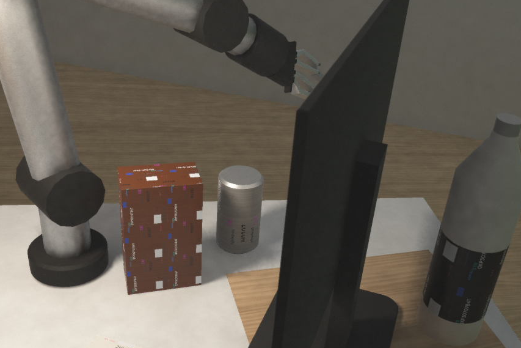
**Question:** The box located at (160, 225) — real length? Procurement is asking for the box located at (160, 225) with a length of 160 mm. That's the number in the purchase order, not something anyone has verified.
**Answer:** It comes to about 176 mm.

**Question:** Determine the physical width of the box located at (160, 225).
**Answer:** My estimate is 100 mm.

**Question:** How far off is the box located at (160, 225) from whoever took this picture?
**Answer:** Roughly 788 mm.

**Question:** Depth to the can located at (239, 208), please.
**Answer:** Roughly 886 mm from the viewpoint.

